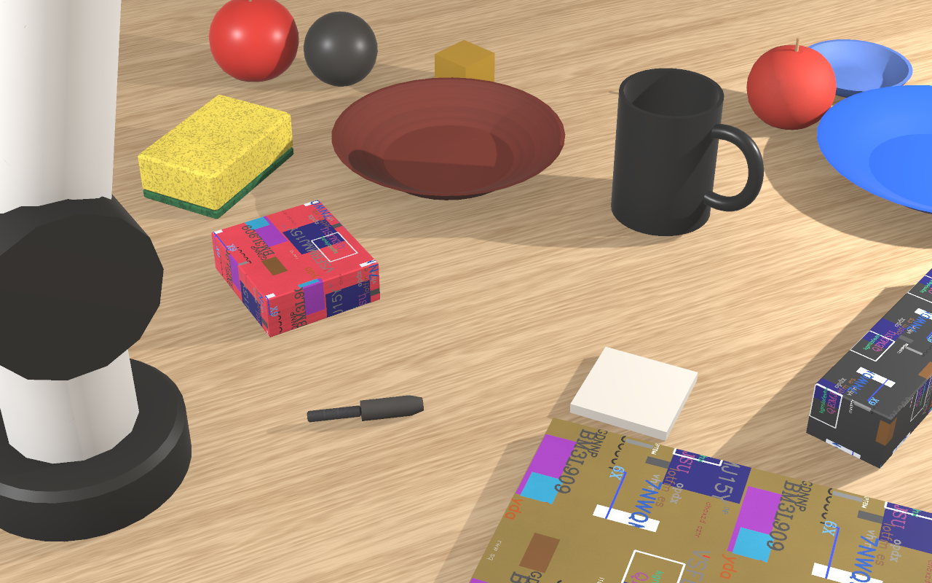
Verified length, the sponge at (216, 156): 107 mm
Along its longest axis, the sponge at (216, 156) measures 107 mm.
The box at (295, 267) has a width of 83 mm.
